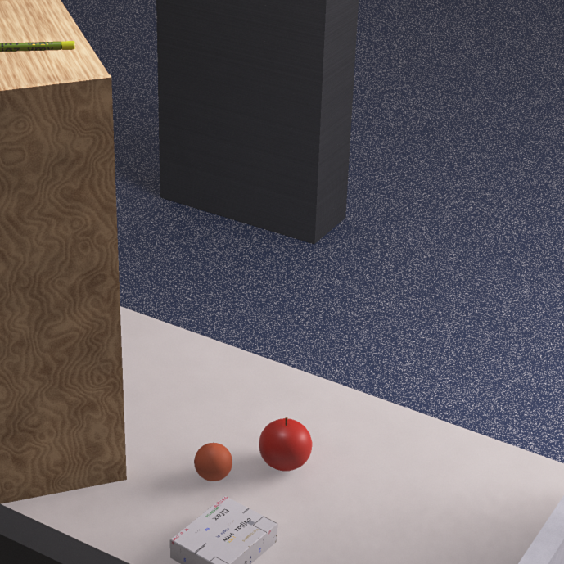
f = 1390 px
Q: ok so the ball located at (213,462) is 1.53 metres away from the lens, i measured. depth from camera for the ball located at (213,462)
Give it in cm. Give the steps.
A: Distance from the camera = 153.0 cm (from the question)
No estimate is needed, so the answer is 153.0 cm.
